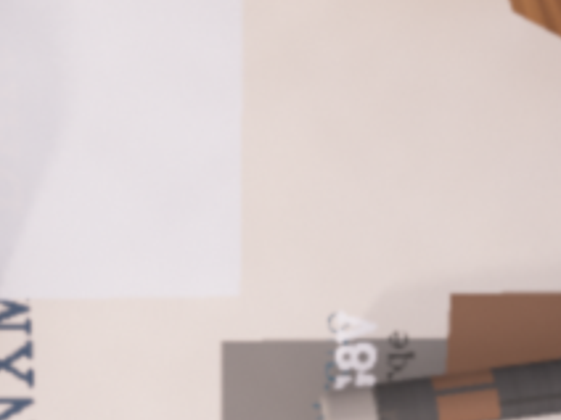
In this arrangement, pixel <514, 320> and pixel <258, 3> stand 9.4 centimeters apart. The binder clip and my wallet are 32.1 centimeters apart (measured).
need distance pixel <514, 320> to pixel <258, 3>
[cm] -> 9.4 centimeters.
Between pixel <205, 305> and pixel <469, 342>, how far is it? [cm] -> About 6.1 centimeters.
